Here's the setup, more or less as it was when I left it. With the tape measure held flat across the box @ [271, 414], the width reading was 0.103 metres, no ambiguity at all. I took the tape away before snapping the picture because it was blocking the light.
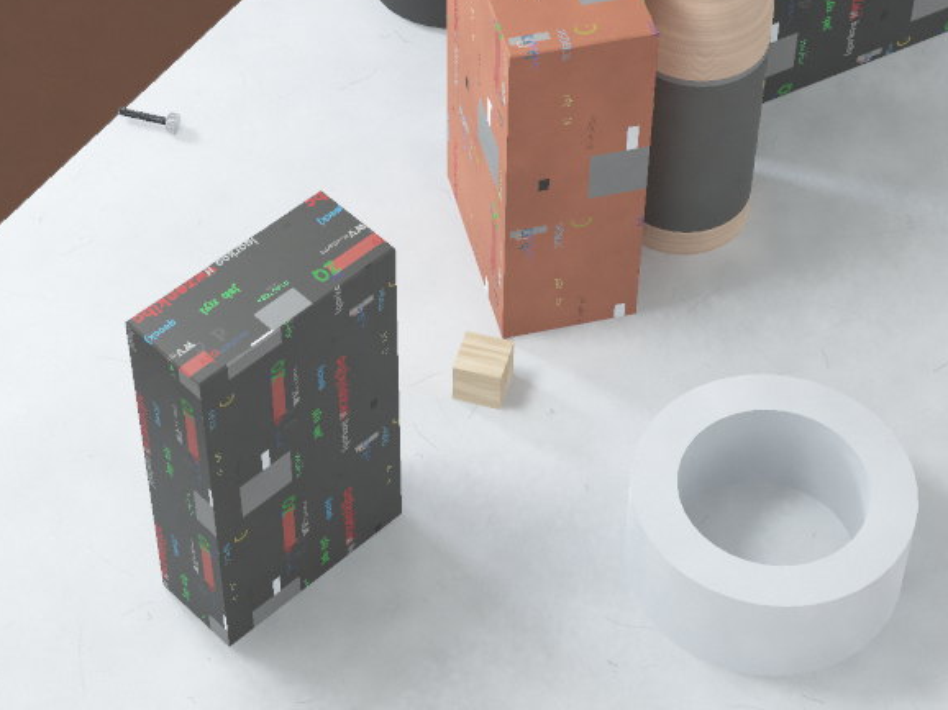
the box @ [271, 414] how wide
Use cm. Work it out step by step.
True span = 10.3 cm (as stated)
Answer: 10.3 cm
